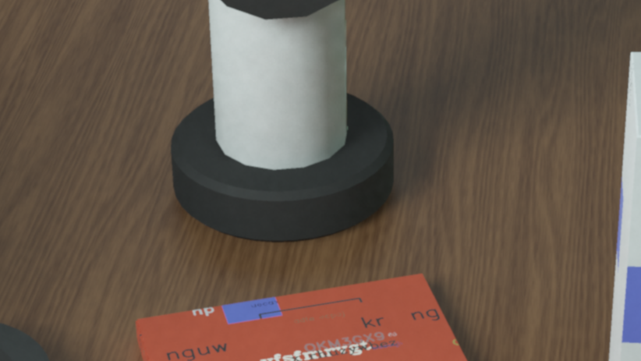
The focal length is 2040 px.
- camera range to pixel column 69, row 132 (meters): 1.284
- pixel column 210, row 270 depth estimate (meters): 1.152
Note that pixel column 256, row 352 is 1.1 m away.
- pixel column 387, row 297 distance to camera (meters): 1.14
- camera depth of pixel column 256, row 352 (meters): 1.1
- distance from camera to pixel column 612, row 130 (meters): 1.314
